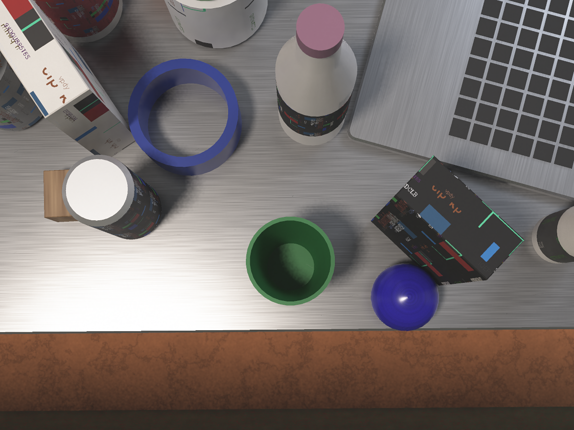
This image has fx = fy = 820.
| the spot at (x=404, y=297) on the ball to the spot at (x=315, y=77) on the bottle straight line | 20.5 cm |
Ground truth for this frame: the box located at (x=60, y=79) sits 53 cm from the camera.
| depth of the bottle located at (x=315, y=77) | 53 cm |
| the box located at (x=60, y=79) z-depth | 53 cm |
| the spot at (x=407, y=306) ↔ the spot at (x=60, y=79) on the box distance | 30.1 cm |
